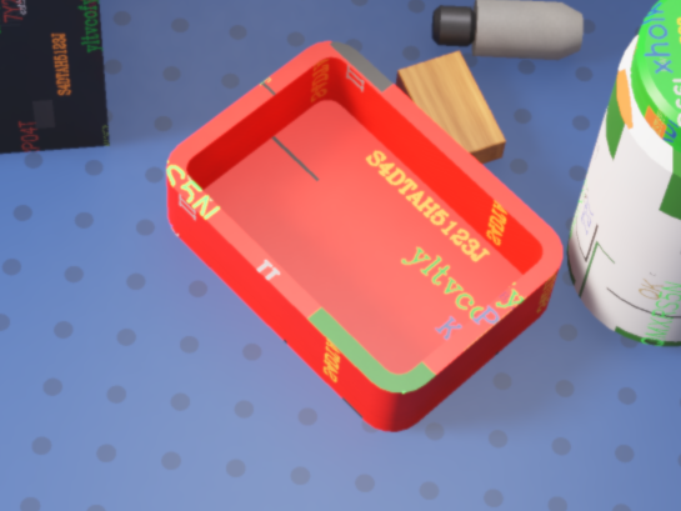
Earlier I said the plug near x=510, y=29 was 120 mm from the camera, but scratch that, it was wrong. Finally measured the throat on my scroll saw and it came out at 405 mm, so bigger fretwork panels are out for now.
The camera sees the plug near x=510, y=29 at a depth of 726 mm.
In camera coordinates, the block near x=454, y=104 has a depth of 718 mm.
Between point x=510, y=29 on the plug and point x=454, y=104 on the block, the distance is 33 mm.
